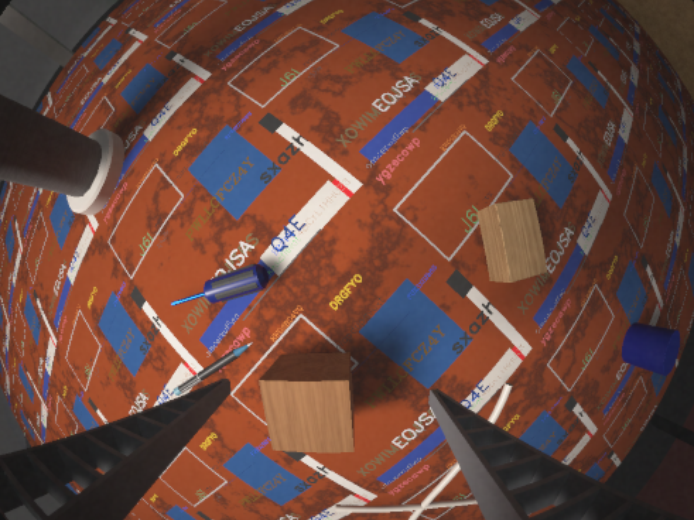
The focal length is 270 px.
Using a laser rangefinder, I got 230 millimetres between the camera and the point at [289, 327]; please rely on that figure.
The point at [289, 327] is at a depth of 230 millimetres.
